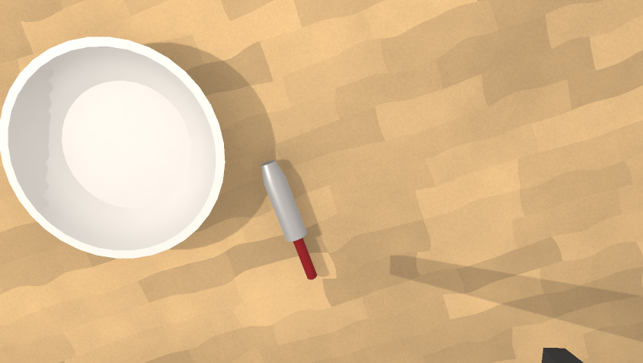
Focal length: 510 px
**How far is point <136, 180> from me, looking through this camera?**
Around 189 millimetres.

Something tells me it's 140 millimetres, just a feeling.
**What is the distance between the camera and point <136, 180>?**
Around 189 millimetres.

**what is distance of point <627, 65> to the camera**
Around 178 millimetres.

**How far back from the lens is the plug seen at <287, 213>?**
Around 187 millimetres.

